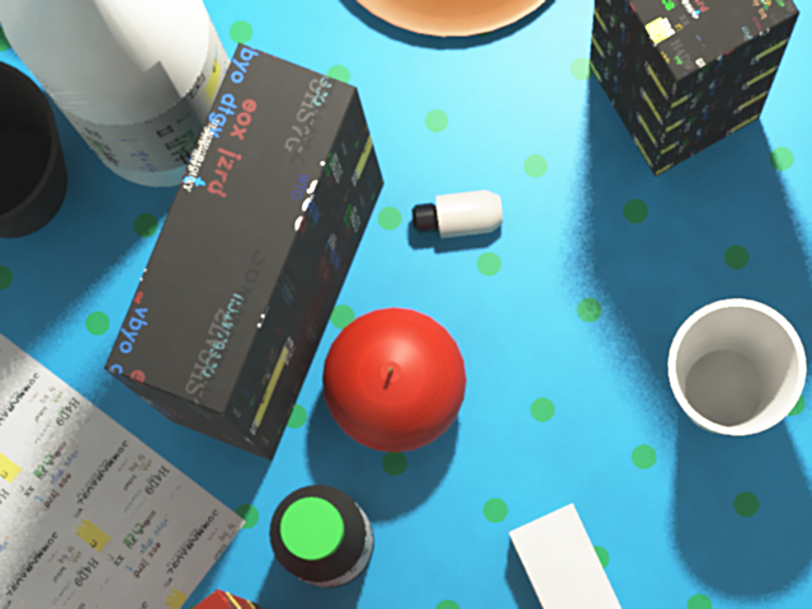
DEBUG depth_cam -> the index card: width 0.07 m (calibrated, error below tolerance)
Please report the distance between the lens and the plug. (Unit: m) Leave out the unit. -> 1.41
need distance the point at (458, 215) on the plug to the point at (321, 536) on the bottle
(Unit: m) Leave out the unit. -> 0.21
